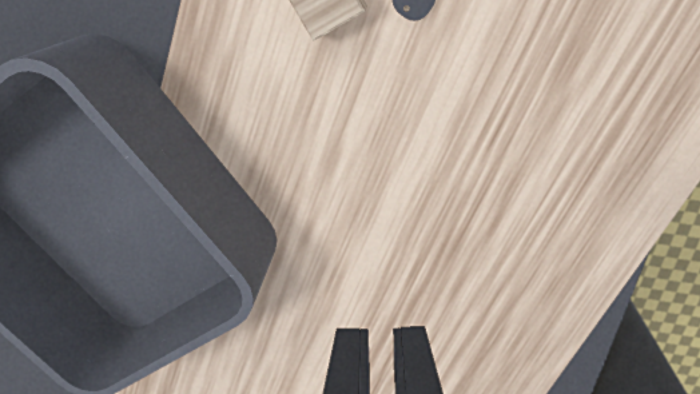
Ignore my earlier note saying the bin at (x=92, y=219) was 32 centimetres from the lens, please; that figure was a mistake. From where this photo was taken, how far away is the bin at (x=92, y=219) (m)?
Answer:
around 0.43 metres
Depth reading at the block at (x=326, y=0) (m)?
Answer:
around 0.327 metres
